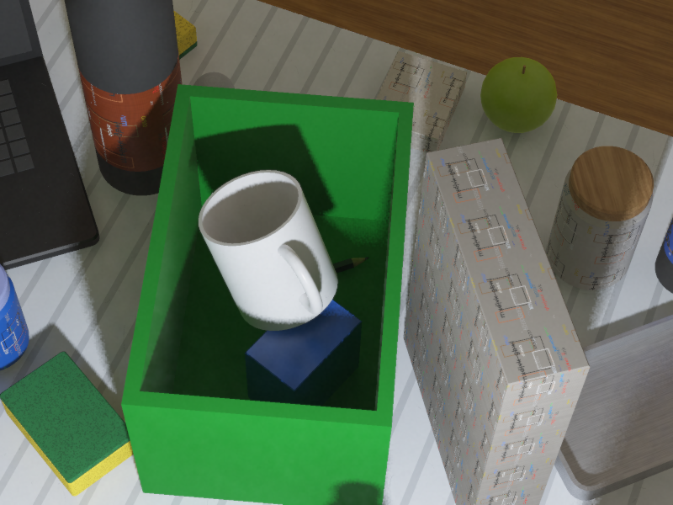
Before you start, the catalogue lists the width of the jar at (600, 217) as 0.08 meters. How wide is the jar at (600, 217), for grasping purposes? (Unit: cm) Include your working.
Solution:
True size = 8.0 cm, as given
So the width is 8.0 cm.
